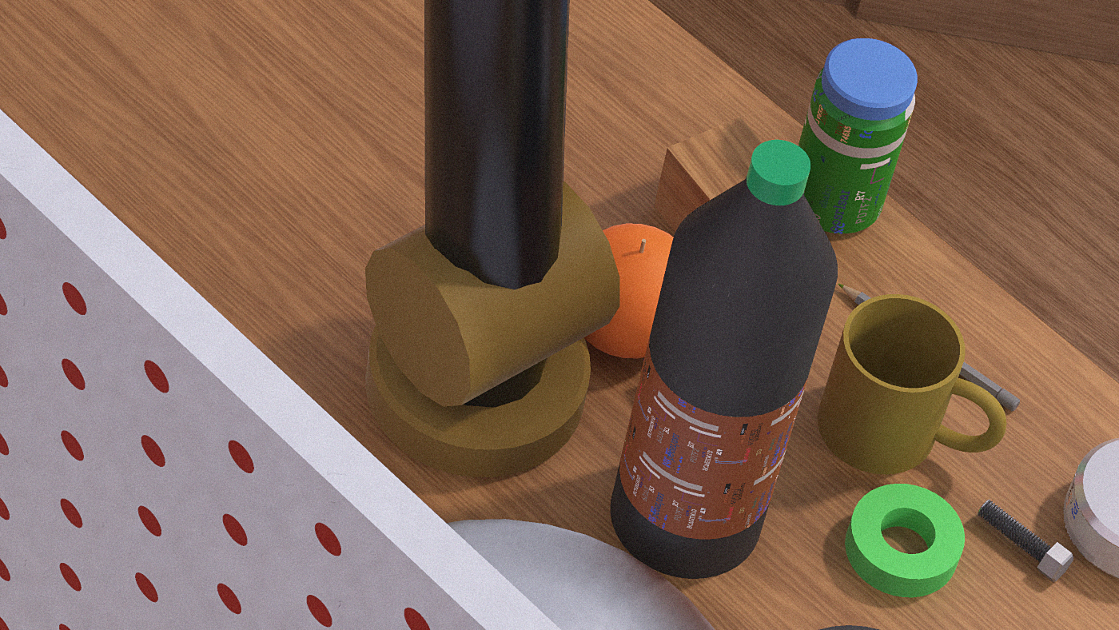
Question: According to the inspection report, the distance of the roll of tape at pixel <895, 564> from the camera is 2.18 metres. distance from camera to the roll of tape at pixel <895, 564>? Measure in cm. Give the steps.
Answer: Distance from the camera = 218.0 cm (as stated)
No estimate is needed, so the answer is 218.0 cm.
